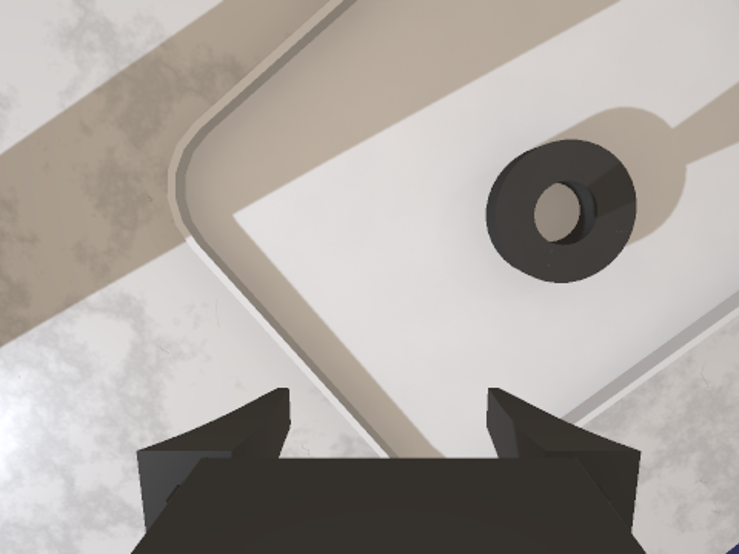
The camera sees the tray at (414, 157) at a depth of 21.9 centimetres.
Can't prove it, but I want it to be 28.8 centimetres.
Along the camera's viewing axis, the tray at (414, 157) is 21.9 centimetres out.
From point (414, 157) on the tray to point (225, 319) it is 14 centimetres.
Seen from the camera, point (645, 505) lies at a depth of 25.5 centimetres.
